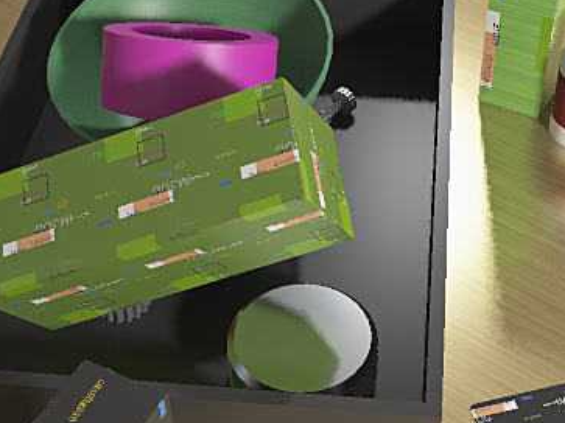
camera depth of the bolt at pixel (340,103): 83.9 centimetres
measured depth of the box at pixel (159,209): 62.4 centimetres
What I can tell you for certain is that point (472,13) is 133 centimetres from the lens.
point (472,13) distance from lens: 133 centimetres
